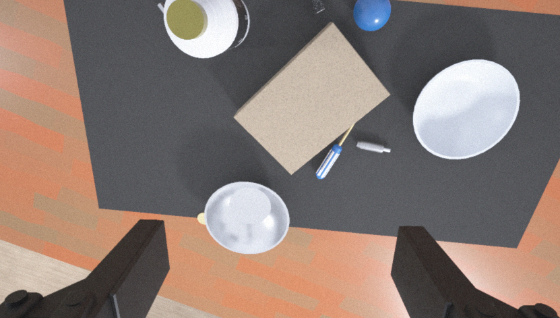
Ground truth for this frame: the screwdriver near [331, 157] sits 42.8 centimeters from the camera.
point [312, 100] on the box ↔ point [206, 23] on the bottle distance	15.8 centimeters
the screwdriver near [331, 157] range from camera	42.8 centimeters
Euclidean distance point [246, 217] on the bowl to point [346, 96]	23.5 centimeters
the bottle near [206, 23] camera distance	25.9 centimeters
